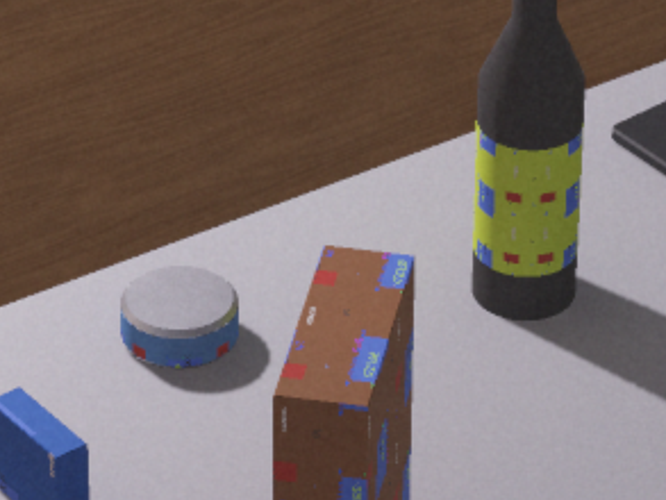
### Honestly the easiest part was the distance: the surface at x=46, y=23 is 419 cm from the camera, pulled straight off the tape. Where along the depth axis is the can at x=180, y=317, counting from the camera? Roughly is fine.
372 cm

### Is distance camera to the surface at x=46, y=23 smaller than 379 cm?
No

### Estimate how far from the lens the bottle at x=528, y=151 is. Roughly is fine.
369 cm

